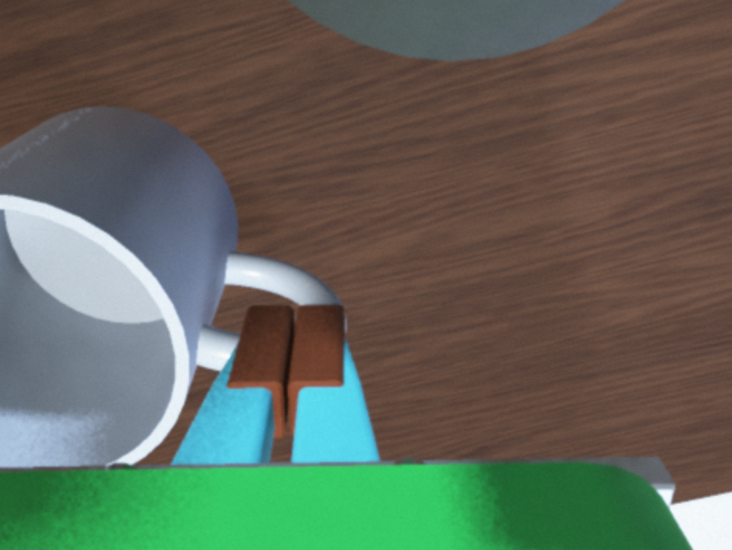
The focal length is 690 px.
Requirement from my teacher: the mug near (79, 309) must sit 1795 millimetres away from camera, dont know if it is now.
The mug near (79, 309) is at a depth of 234 millimetres.
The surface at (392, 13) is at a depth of 72 millimetres.
